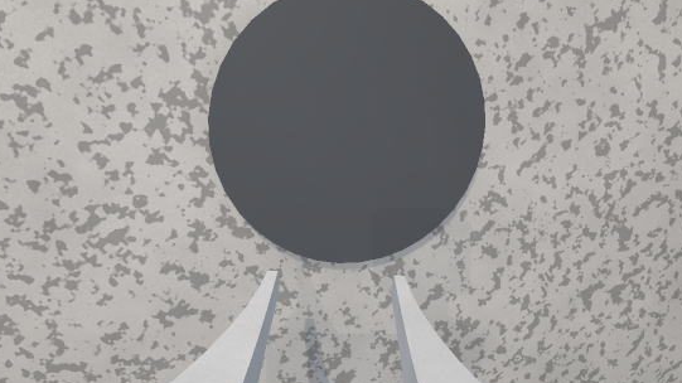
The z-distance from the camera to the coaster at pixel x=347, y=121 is 14 centimeters.
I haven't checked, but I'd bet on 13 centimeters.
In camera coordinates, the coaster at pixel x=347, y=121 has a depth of 14 centimeters.
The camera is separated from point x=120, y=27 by 12 centimeters.
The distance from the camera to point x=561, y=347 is 19 centimeters.
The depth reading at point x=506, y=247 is 17 centimeters.
